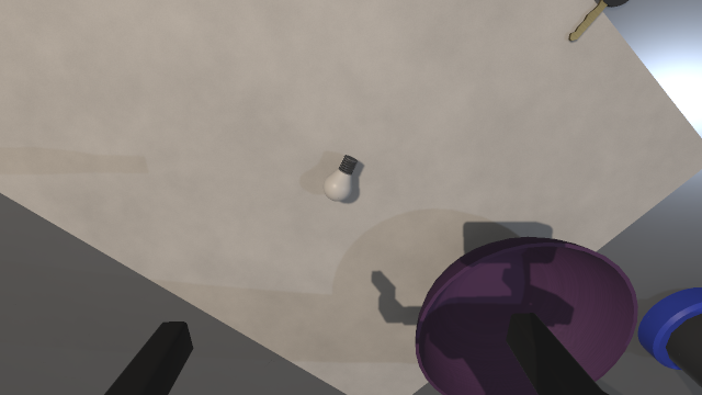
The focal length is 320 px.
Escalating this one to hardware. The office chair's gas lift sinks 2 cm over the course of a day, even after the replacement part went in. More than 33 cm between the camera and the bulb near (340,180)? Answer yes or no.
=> No
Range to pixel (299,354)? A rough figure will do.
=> About 34 cm
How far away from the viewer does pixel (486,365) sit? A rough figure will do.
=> About 32 cm
